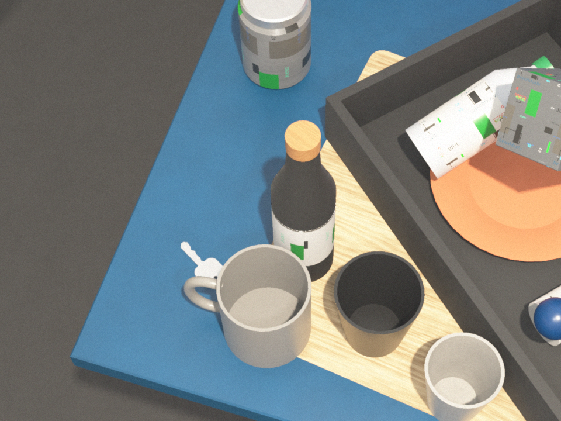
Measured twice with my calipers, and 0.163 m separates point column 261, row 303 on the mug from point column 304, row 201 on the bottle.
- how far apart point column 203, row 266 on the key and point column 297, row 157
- 0.236 m
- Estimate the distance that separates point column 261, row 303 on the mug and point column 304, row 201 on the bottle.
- 0.163 m
